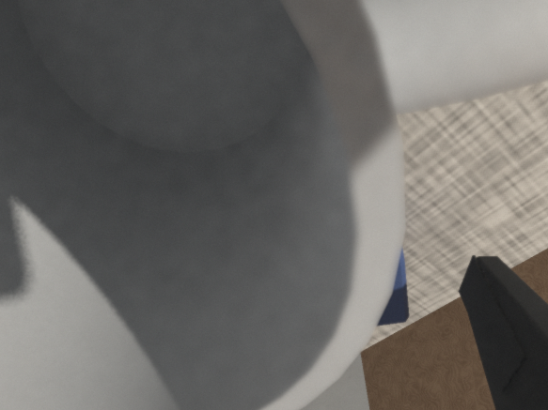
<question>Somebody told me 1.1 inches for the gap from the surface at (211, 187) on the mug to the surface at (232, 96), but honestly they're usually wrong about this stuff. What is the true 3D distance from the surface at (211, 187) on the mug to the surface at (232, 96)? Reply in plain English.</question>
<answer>Around 1 inch.</answer>
